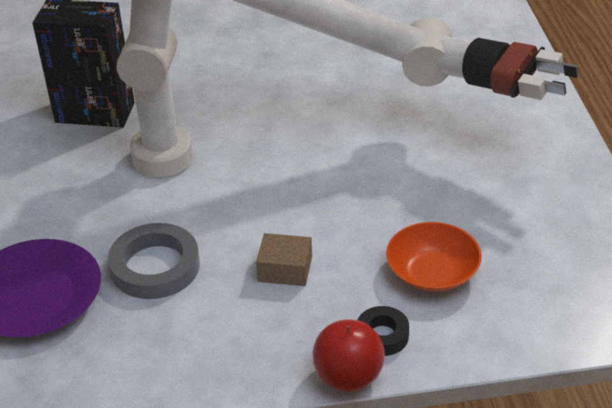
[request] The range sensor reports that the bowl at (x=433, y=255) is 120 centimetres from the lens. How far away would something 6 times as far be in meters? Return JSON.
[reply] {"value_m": 7.2}
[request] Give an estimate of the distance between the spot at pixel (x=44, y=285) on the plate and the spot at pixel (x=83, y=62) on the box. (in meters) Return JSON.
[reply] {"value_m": 0.29}
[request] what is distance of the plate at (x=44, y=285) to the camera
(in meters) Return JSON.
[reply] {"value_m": 1.19}
